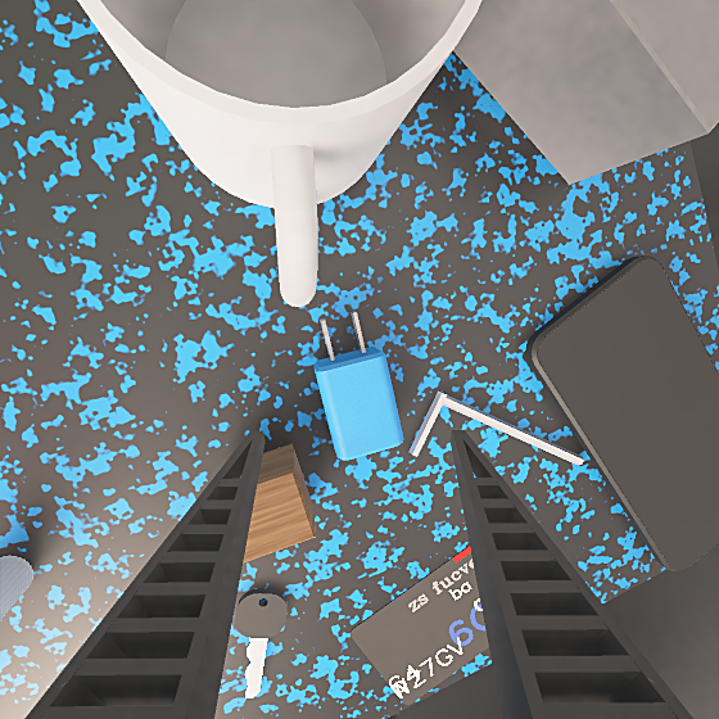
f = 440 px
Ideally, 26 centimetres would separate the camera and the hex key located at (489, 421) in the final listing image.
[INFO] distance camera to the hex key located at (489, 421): 20 centimetres
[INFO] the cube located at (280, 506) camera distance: 16 centimetres
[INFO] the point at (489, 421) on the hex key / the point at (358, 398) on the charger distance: 7 centimetres
